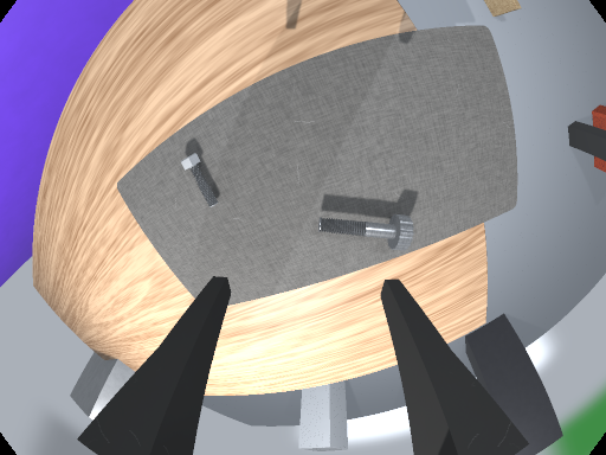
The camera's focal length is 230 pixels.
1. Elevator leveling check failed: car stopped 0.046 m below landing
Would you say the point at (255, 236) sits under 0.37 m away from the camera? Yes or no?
yes
